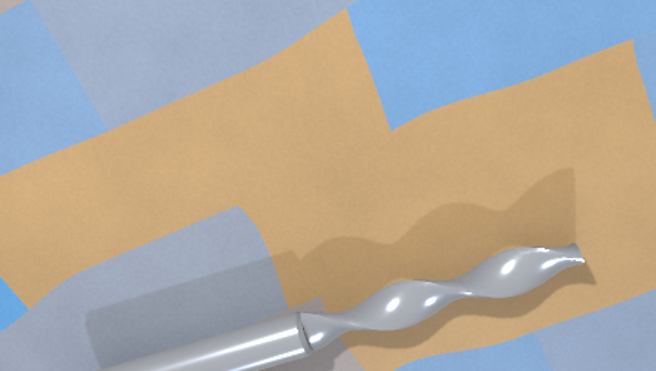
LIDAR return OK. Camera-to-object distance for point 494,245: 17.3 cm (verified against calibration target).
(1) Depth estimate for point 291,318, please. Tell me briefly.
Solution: 17.5 cm from the camera.
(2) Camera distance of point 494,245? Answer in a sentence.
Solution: It's 17.3 cm, as stated.
